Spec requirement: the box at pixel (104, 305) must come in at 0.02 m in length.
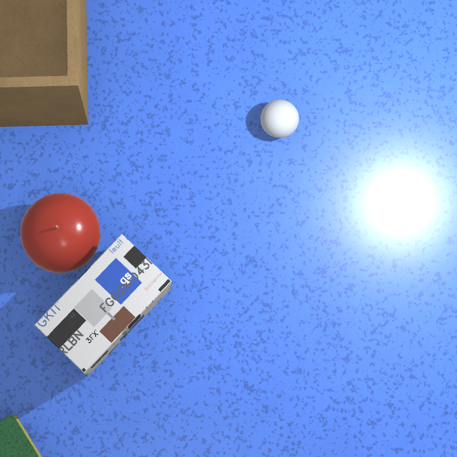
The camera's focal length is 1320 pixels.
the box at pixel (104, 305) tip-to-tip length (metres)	0.12
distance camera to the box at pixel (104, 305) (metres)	1.29
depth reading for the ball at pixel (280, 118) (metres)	1.35
